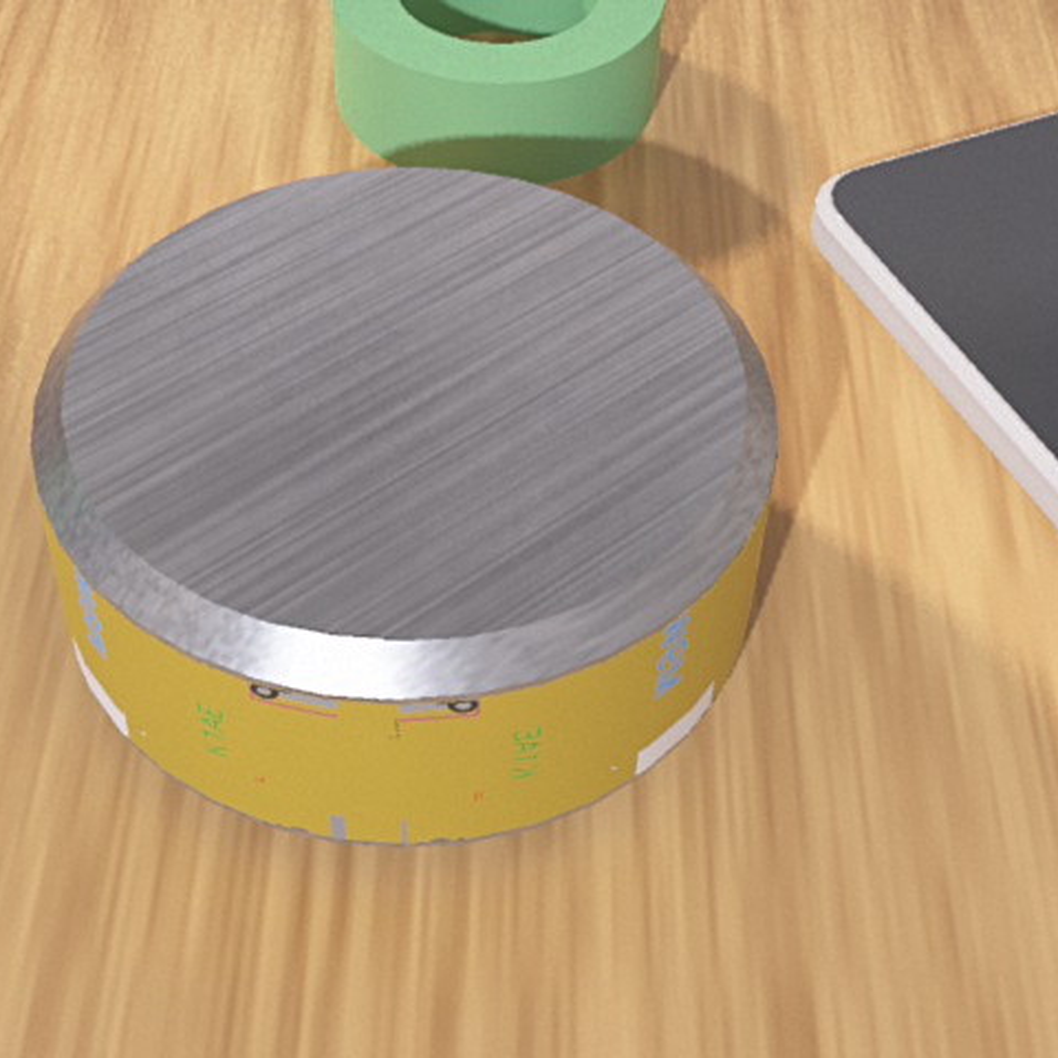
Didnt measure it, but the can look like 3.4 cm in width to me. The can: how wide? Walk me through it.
Distance: about 21.2 cm
Opposite edges: (40, 508), (768, 508)
Apparent size = 768 - 40 = 728 px
Focal length: about 1950 px
Real size = distance * apparent size / focal length = 21.2 * 728 / 1950 = 7.9 cm
